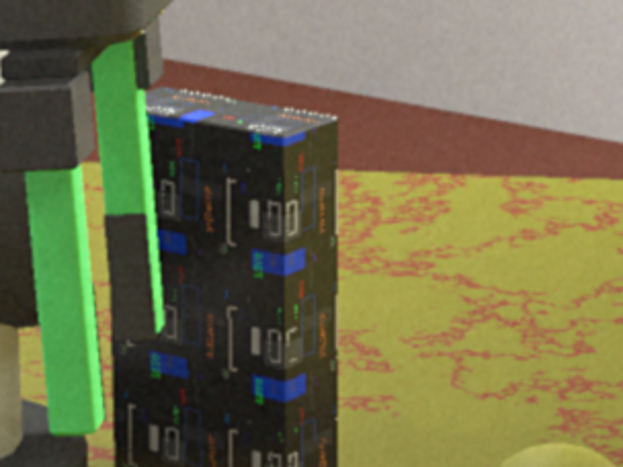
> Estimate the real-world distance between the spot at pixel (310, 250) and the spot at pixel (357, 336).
approximately 25.1 centimetres
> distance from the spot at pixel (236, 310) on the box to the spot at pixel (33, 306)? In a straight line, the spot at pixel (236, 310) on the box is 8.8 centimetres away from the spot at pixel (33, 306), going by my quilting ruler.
8.8 centimetres
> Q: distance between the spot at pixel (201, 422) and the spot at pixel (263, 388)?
approximately 3.9 centimetres
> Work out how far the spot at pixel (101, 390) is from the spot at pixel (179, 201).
approximately 39 centimetres
